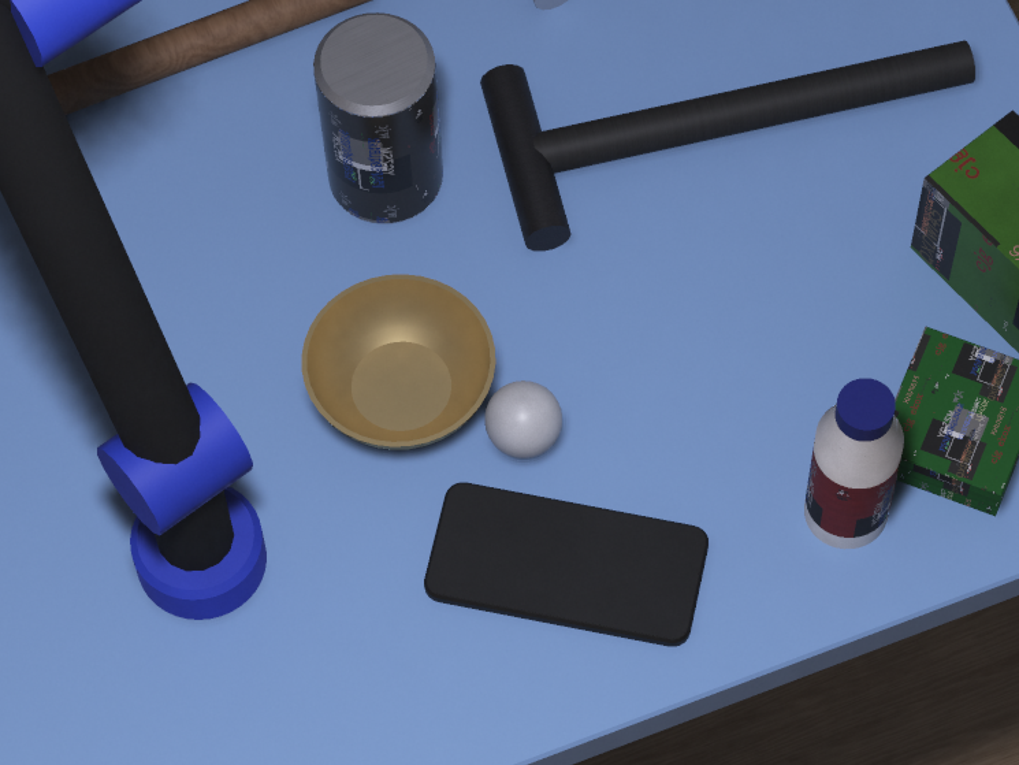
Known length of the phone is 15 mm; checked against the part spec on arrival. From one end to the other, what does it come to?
About 15cm, going by the photo. Is 15 mm a typo?
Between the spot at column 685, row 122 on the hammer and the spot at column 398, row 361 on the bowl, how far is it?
Roughly 22cm.
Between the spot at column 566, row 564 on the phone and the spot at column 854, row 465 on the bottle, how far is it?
Roughly 17cm.
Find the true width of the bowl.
Roughly 10cm.
